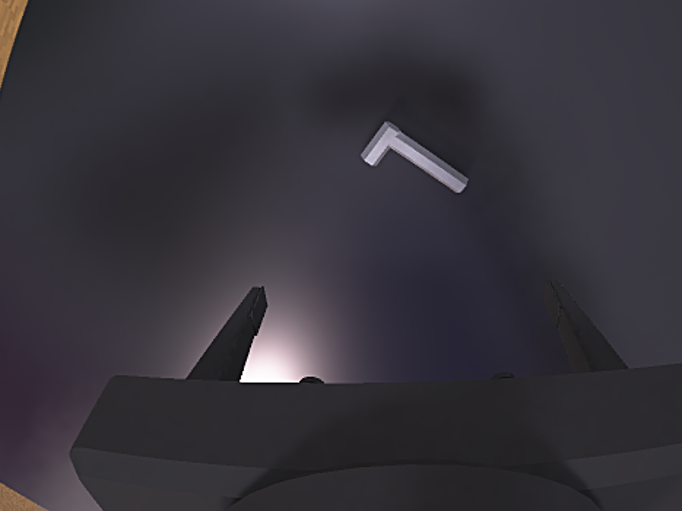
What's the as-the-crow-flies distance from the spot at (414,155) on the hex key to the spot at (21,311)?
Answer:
approximately 26 cm
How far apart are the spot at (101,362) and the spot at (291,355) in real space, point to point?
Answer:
approximately 13 cm
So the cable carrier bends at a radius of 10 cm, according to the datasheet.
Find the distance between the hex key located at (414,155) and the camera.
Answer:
approximately 19 cm
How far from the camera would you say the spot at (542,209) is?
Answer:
approximately 21 cm
